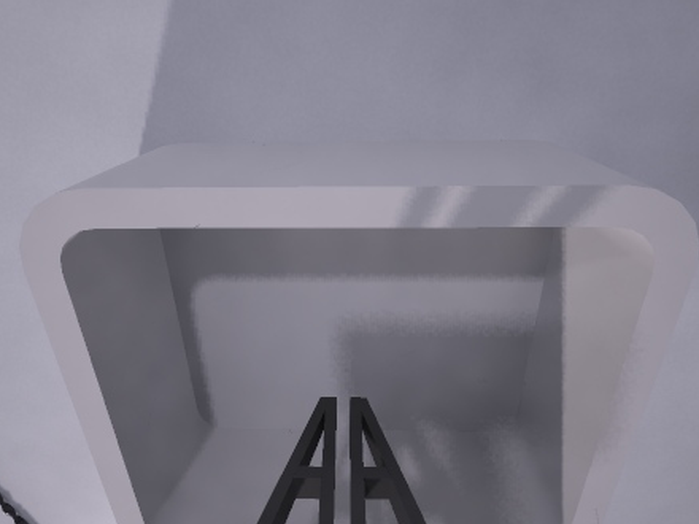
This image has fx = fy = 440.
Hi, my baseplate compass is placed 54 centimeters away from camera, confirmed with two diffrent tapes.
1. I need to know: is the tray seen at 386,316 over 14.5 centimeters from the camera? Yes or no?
no
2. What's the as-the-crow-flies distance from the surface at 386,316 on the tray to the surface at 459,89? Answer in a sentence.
As the crow flies, the surface at 386,316 on the tray to the surface at 459,89 is 6 centimeters.
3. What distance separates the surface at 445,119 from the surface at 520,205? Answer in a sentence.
The direct distance between the surface at 445,119 and the surface at 520,205 works out to 4.2 centimeters.
